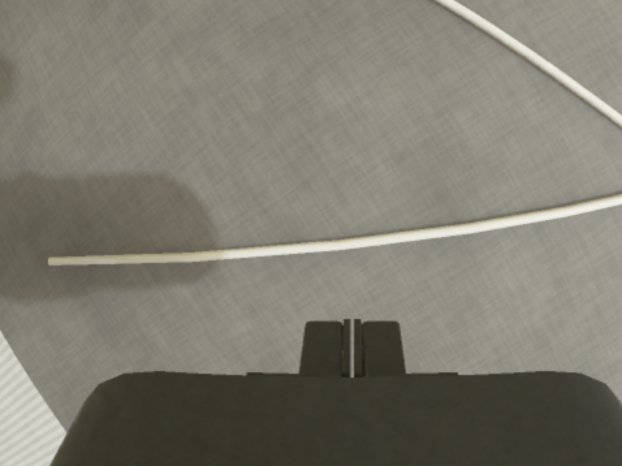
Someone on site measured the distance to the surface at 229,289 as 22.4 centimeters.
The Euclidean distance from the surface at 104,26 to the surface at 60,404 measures 21.8 centimeters.
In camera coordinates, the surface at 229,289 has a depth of 22.4 centimeters.
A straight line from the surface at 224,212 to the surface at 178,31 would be 9 centimeters long.
